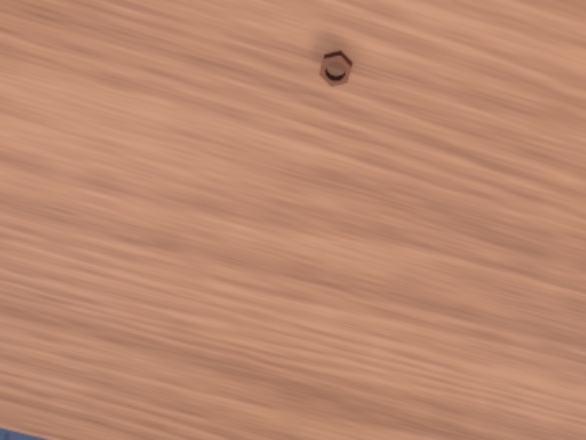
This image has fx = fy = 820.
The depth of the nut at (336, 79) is 367 millimeters.
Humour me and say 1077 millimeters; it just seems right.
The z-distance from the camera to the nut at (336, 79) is 367 millimeters.
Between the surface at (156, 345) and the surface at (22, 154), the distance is 126 millimeters.
